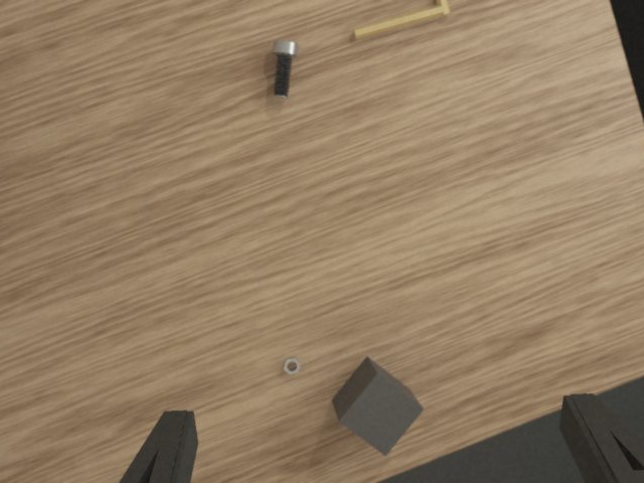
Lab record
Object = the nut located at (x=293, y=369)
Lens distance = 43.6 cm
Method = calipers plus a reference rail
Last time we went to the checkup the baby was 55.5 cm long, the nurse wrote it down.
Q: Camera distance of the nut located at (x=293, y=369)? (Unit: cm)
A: 43.6
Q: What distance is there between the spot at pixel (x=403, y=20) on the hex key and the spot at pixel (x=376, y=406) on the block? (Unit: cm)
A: 23
